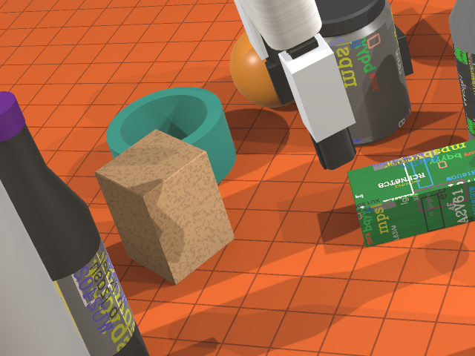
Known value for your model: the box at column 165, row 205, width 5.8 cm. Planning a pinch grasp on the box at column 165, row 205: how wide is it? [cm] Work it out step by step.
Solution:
Actual size = 5.8 cm (given)
No estimate is needed, so the answer is 5.8 cm.
